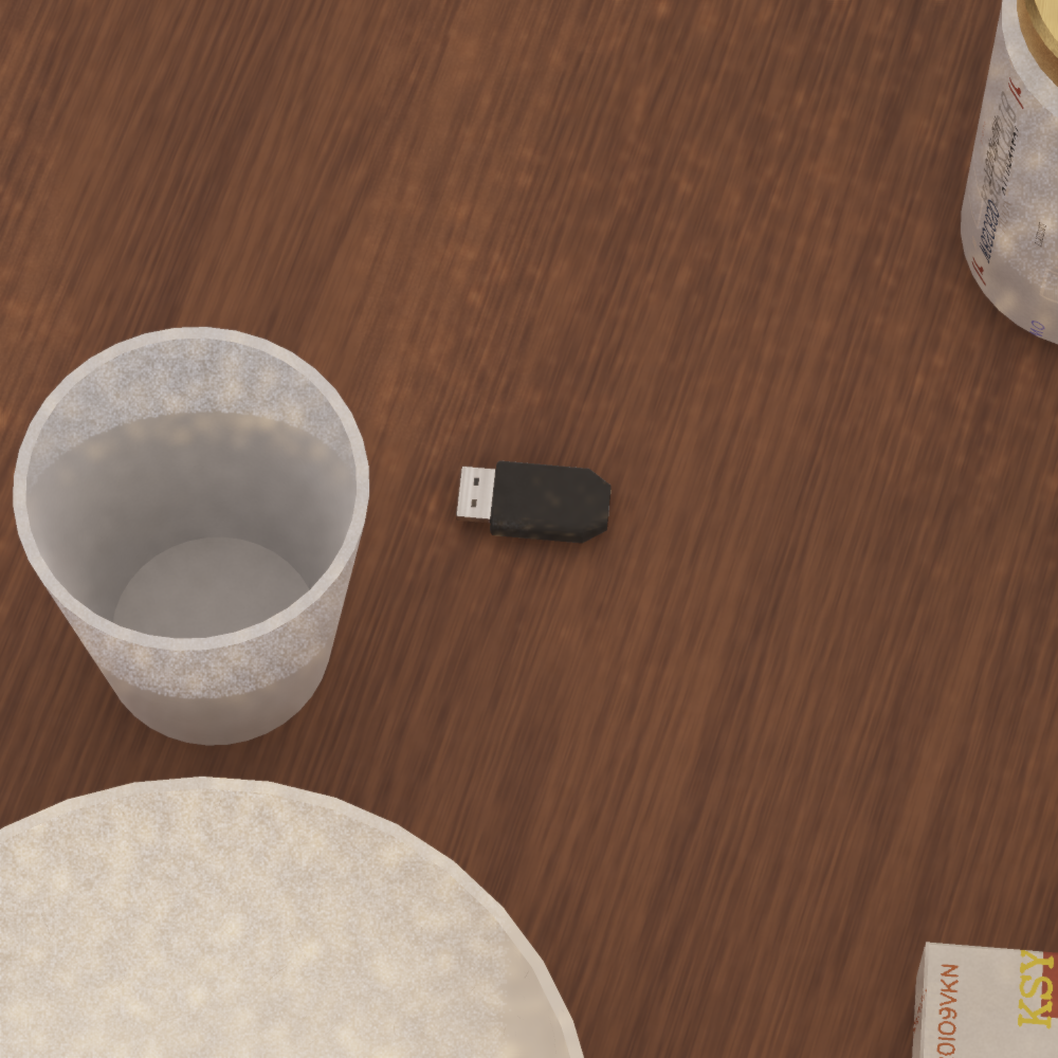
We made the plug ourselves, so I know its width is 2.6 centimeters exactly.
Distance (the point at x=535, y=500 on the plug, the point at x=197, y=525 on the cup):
11.5 centimeters
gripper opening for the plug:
2.6 centimeters
